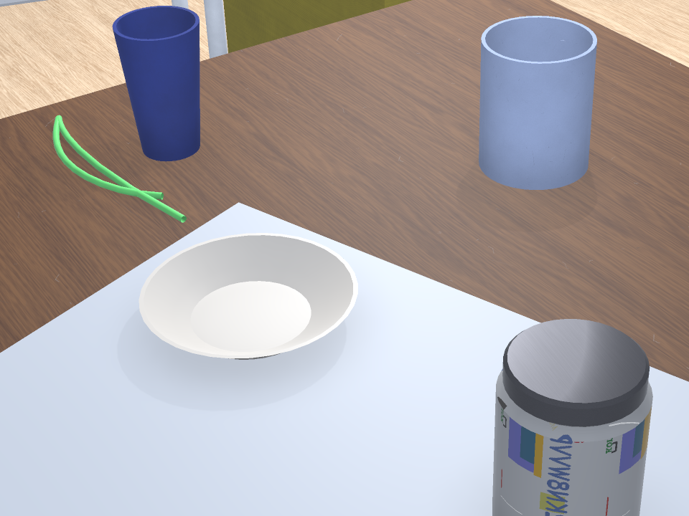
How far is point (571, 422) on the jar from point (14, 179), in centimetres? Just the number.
58.6
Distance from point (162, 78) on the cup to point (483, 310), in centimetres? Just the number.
32.5
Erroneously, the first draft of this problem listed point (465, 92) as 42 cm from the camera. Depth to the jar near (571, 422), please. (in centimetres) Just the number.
64.5
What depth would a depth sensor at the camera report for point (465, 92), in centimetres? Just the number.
117.2
